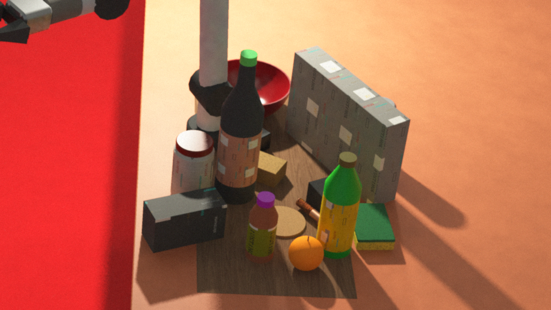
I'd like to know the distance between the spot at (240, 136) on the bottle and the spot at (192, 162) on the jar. approx 10 cm
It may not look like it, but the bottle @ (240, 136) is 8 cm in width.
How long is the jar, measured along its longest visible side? 11 cm end to end.
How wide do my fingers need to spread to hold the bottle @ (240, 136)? Based on your figure, 8 cm.
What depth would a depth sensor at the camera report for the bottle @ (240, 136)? It's 254 cm away.
